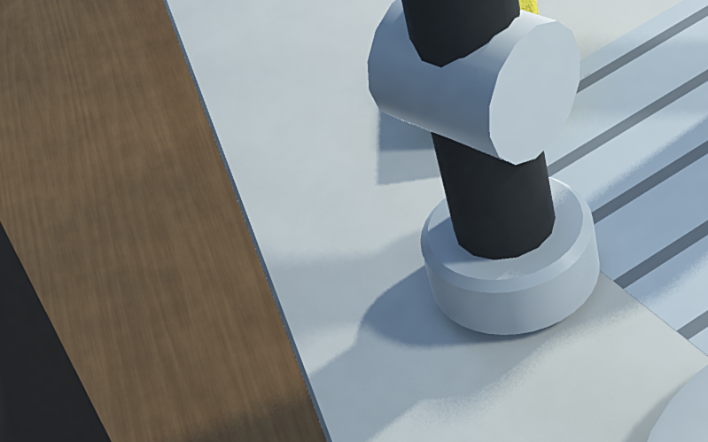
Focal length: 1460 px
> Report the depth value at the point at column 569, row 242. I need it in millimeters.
646 mm
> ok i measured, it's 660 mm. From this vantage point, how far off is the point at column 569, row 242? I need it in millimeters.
660 mm
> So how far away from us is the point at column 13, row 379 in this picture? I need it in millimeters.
1030 mm
